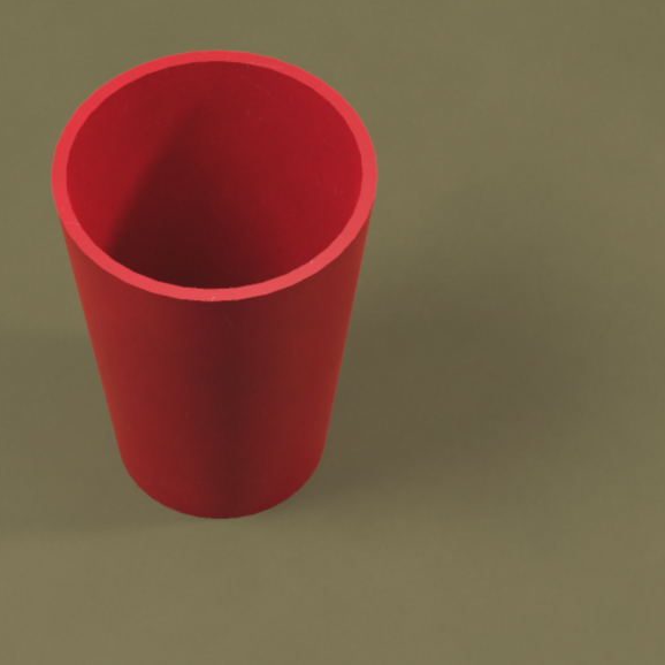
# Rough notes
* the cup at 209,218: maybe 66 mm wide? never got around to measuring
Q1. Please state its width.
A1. about 63 mm

